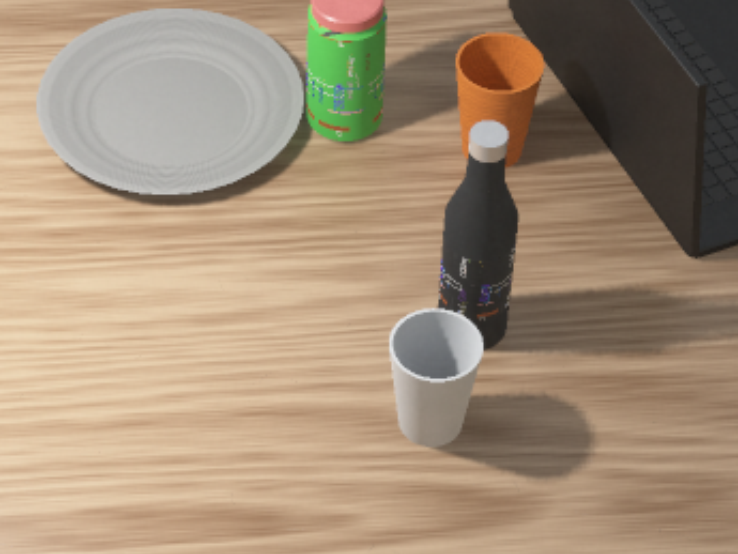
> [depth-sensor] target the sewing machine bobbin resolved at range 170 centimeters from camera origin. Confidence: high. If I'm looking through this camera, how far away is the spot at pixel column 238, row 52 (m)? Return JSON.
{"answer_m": 2.1}
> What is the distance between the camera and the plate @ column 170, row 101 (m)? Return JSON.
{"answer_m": 2.07}
